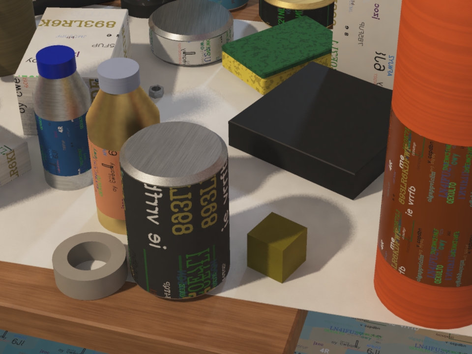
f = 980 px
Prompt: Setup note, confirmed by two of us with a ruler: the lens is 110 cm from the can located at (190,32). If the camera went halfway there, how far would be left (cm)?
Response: Going by the figure you gave, it's 55cm.

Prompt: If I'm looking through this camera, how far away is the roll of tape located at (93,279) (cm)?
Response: That's 80.6cm.

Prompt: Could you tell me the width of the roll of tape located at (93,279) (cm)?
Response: 6cm wide.

